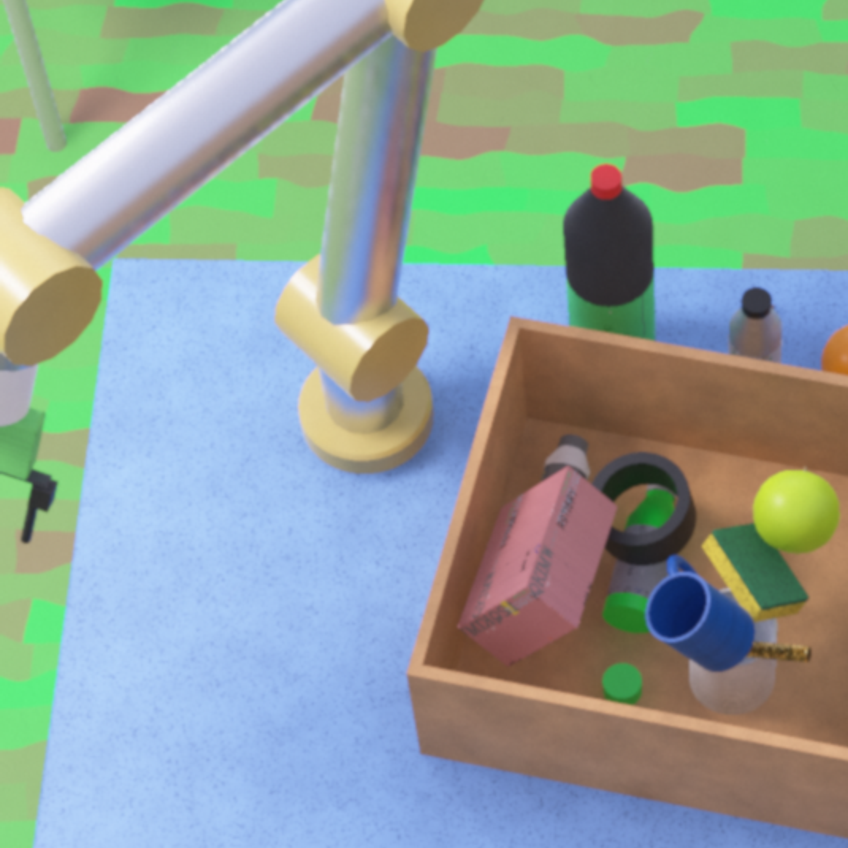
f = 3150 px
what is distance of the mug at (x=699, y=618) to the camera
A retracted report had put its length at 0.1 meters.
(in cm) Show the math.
Physical span ≈ 10.6 cm
Opposite edges: (656, 586), (744, 659)
Span in the image = √((744 − 656)² + (659 − 586)²) = 114 px
Depth = focal length × physical span ÷ span in the image = 3150 × 10.6 ÷ 114 = 292.9 cm
